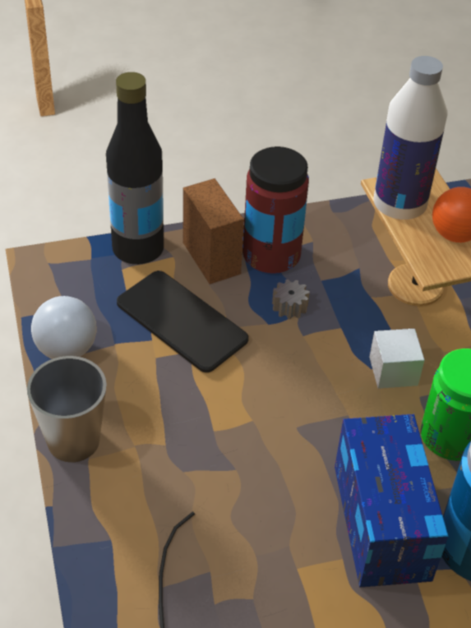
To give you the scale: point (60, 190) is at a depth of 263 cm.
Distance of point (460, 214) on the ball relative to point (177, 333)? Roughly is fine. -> 31 cm
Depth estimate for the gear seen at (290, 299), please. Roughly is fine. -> That's 116 cm.
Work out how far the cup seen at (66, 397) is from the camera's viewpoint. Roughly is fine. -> The camera is 104 cm from the cup seen at (66, 397).
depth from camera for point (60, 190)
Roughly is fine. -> According to the information above, 263 cm.
